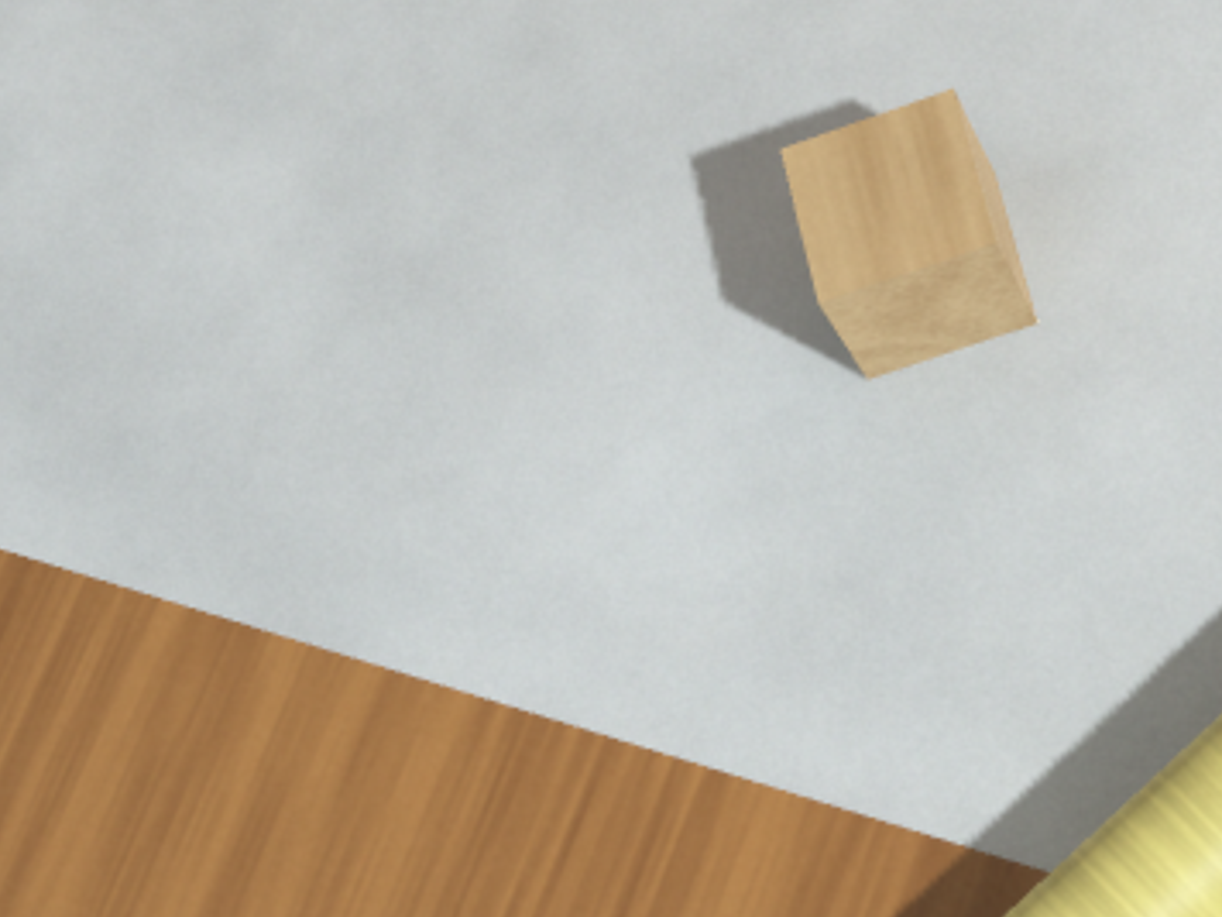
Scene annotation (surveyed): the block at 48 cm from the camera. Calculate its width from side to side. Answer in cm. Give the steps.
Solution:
Depth = 48.0 cm (your figure)
Edge pixels: (811, 266), (1003, 203)
Span in pixels = √((1003 - 811)² + (266 - 203)²) = 202 px
Focal length ≈ 3060 px
True span = depth × span in pixels / focal length = 48.0 × 202 / 3060 = 3.2 cm
